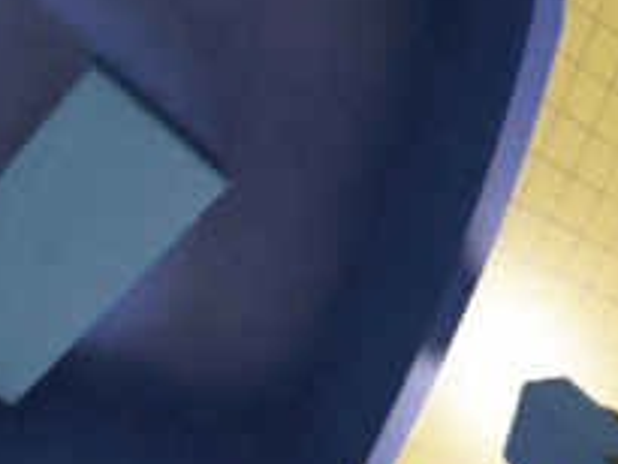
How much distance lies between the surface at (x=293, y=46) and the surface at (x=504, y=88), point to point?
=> 1.6 in
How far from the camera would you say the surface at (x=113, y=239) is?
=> 4 in
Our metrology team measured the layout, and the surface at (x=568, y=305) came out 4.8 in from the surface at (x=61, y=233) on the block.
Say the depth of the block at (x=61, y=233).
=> 3.9 in
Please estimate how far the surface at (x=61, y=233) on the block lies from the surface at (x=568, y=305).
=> 4.8 in
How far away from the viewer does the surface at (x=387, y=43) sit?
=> 4.7 in
